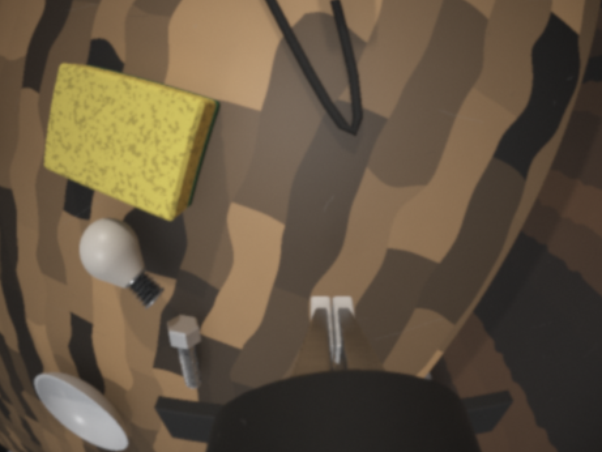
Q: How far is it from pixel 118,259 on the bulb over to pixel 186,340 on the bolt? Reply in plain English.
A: From pixel 118,259 on the bulb to pixel 186,340 on the bolt it is 6.2cm.
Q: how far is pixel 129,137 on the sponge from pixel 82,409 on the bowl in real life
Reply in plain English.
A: A string stretched from pixel 82,409 on the bowl to pixel 129,137 on the sponge would measure 29.9cm.
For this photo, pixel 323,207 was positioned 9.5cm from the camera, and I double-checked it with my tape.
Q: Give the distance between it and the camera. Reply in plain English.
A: The camera sees pixel 323,207 at a depth of 9.5cm.
